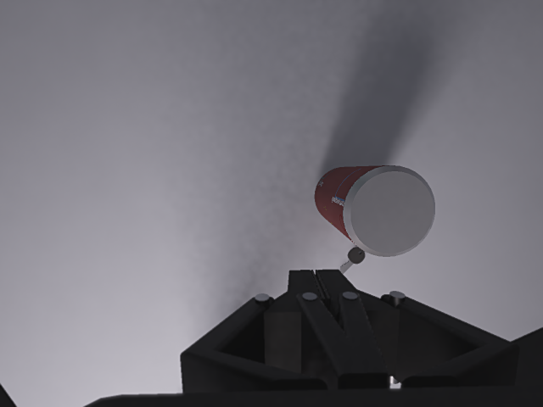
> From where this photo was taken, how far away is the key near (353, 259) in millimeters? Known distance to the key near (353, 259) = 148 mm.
It's 148 mm away.
